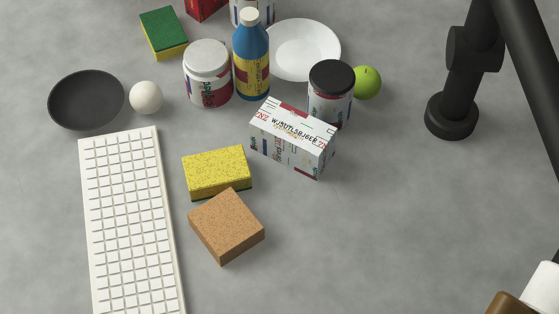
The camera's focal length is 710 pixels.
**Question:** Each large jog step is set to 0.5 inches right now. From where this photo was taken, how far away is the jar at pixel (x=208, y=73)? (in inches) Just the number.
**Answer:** 44.7

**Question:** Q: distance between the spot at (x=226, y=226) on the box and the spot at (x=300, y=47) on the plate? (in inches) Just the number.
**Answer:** 15.7

